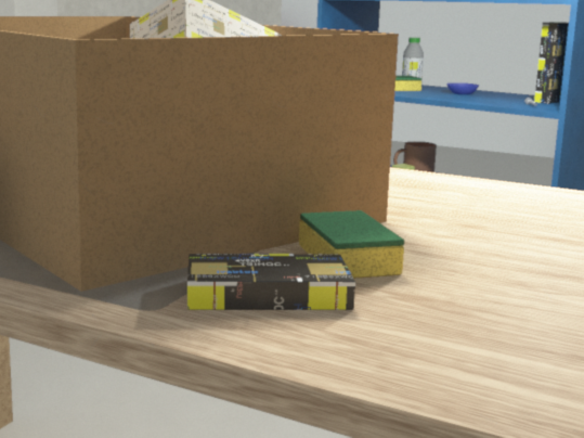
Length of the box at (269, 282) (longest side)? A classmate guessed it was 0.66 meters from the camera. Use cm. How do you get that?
Depth ≈ 67.3 cm
Endpoints: (187, 281), (354, 281)
Size in the image = 354 − 187 = 167 px
Focal length ≈ 800 px
Physical size = depth × size in the image / focal length = 67.3 × 167 / 800 = 14.0 cm
